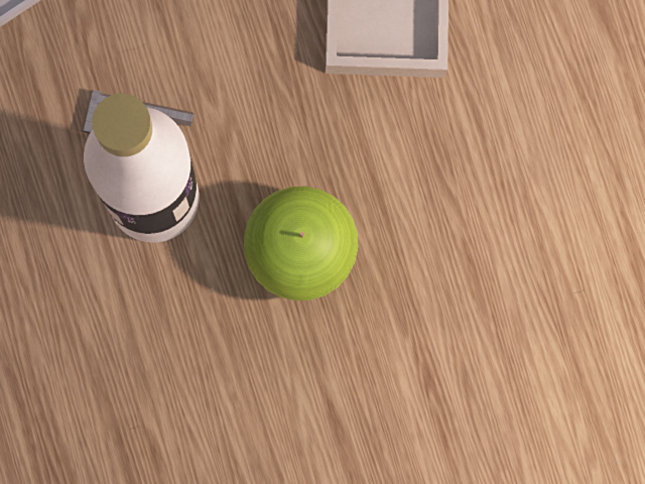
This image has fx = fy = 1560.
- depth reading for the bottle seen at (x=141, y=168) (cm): 85.1
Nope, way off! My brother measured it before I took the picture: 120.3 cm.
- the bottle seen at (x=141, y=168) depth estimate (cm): 120.3
